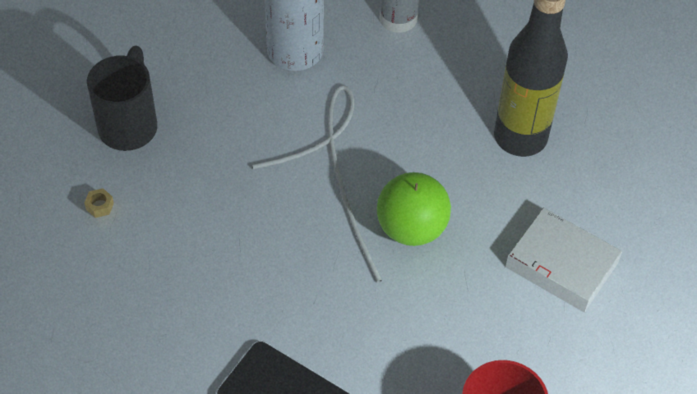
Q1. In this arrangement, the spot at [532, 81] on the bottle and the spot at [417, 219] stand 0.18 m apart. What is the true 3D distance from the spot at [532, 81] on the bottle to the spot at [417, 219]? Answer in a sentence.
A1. It's 0.18 m, as stated.

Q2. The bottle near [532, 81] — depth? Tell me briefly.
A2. Depth: 1.33 m.

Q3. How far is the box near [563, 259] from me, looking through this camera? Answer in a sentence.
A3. The depth is 1.34 m.

